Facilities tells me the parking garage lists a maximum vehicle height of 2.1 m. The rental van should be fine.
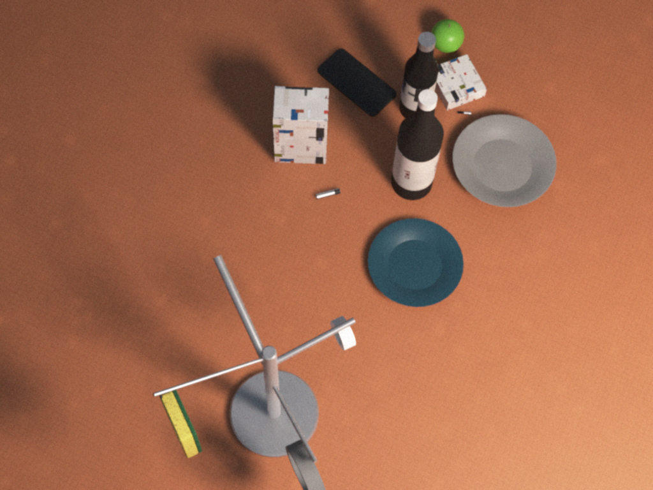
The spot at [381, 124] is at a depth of 2.16 m.
